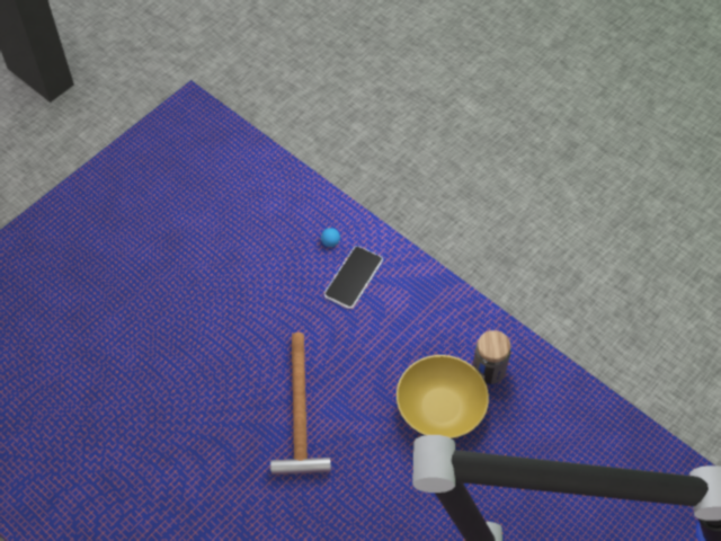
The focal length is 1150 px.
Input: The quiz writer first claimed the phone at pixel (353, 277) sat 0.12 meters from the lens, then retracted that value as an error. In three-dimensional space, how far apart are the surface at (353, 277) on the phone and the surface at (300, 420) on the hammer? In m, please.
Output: 0.34 meters
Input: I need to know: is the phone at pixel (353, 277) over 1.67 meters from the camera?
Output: yes
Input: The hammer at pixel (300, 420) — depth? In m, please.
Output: 2.19 meters
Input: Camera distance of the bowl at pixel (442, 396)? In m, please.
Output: 2.24 meters
